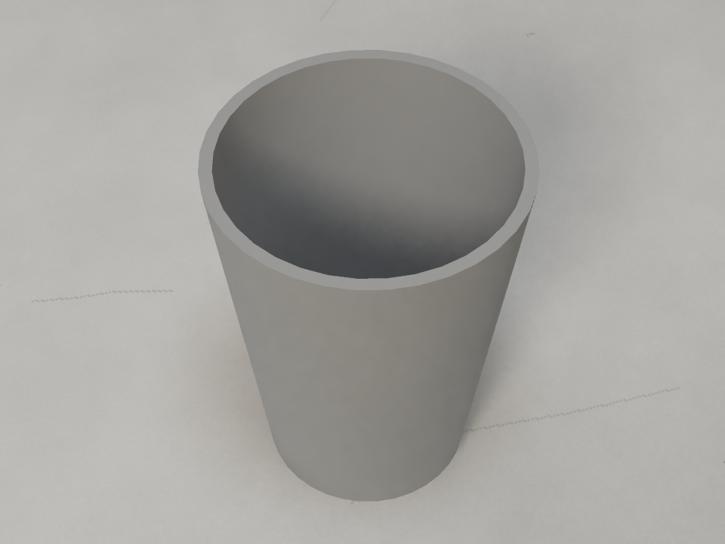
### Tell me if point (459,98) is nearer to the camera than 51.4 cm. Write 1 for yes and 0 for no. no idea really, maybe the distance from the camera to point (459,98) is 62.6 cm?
1

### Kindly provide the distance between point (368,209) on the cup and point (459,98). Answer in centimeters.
~4.5 cm

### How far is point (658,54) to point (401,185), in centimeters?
~16.2 cm

